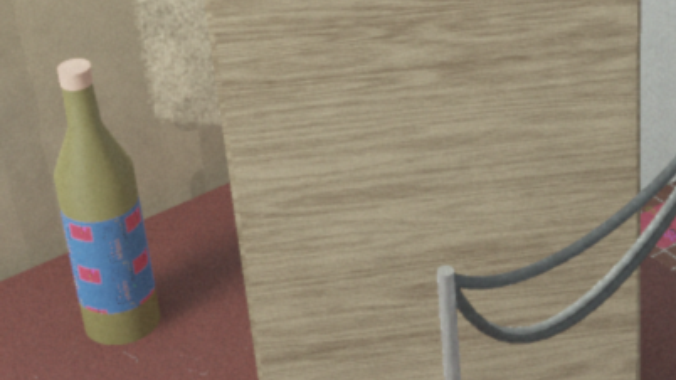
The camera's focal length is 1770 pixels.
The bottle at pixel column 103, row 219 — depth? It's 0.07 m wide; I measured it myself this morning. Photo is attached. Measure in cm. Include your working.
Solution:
Real span ≈ 7.0 cm (as stated)
Edge pixels: (62, 209), (139, 193)
Span in the image = sqrt((139 - 62)^2 + (209 - 193)^2) = 79 px
Depth = focal length * real span / span in the image = 1770 * 7.0 / 79 = 156.8 cm
